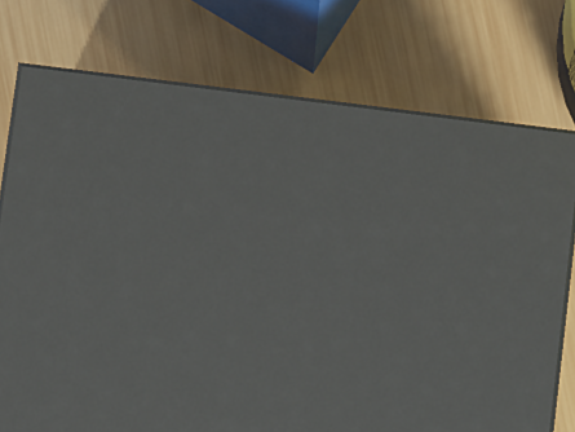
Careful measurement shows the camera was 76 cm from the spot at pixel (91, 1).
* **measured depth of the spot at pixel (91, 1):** 76 cm
